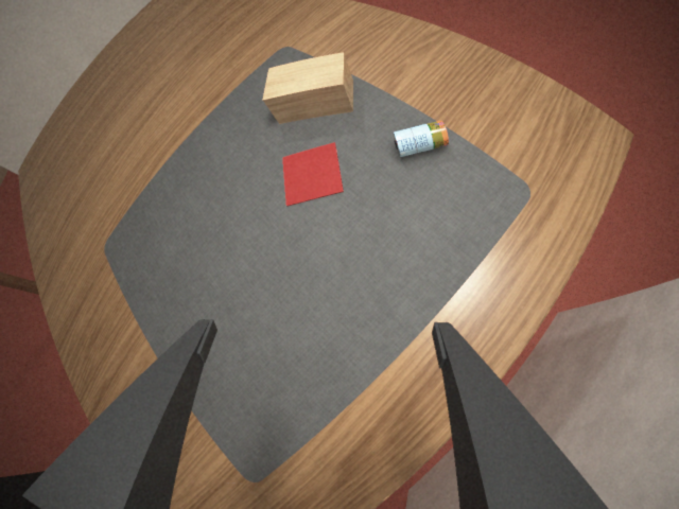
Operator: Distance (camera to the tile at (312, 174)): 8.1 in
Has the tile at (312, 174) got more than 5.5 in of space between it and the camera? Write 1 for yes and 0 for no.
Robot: 1
